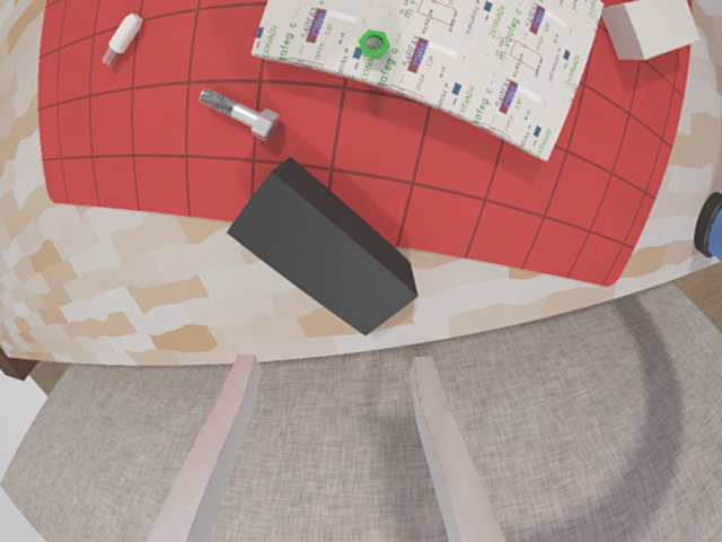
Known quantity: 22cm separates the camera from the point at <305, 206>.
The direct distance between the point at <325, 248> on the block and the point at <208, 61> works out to 21cm.
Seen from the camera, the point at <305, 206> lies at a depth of 22cm.
